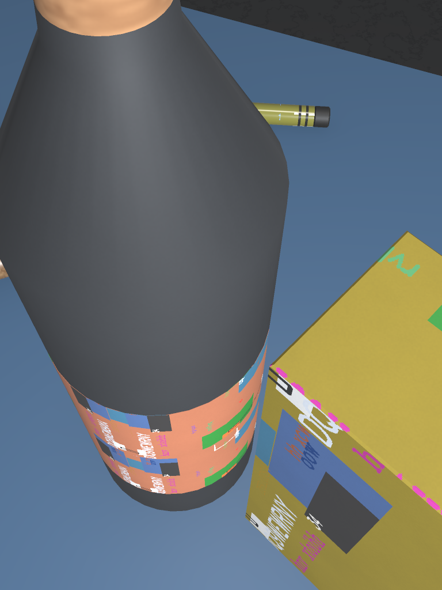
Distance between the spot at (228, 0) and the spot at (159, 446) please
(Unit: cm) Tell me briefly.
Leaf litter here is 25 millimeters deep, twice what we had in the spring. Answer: 151.2 cm
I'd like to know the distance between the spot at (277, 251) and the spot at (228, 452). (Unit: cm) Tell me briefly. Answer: Straight line: 14.2 cm.
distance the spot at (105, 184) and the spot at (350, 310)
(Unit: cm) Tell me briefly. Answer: Around 8.6 cm.
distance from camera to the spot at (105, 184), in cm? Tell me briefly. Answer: 15.9 cm, roughly.
